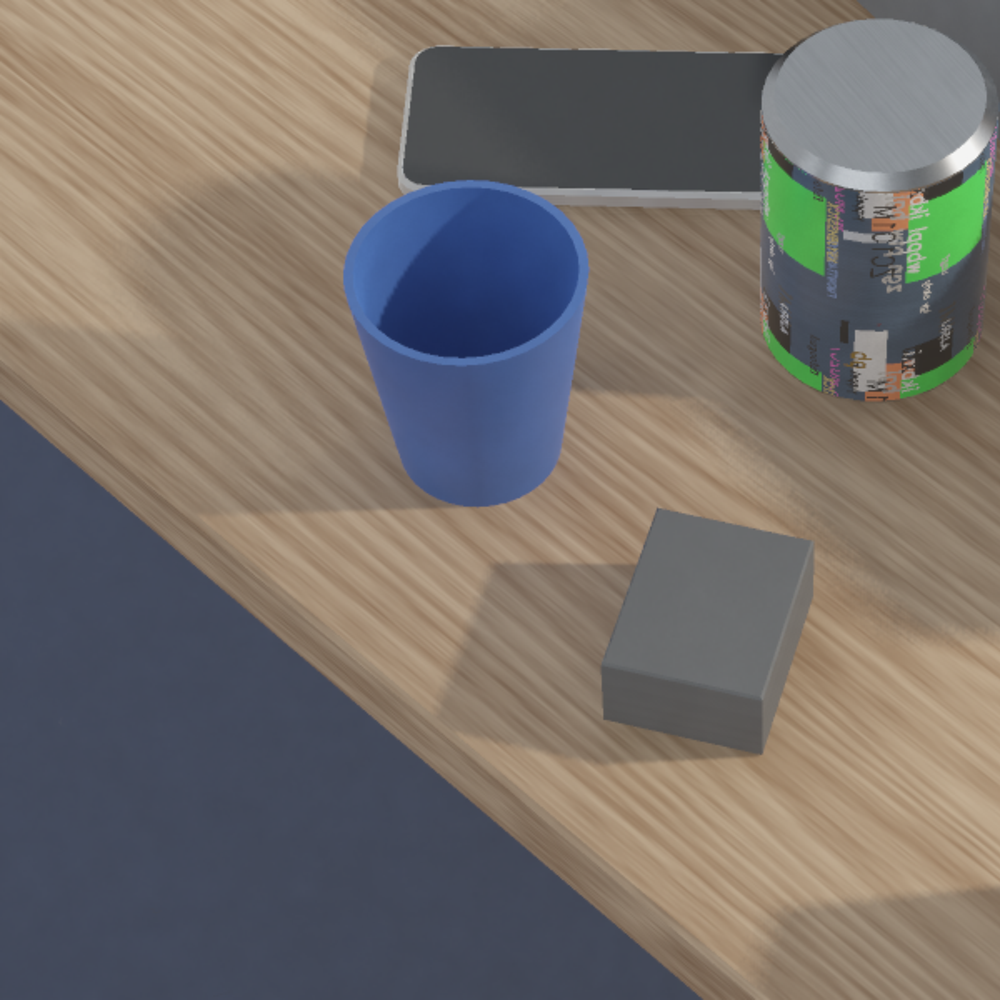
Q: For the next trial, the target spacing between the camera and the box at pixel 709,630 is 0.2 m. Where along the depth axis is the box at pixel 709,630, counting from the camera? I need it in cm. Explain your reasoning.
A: Physical size ≈ 5.6 cm
Opposite edges: (620, 610), (795, 649)
Size in pixels = √((795 − 620)² + (649 − 610)²) = 179 px
Focal length ≈ 3960 px
Depth = focal length × physical size ÷ size in pixels = 3960 × 5.6 ÷ 179 = 123.9 cm
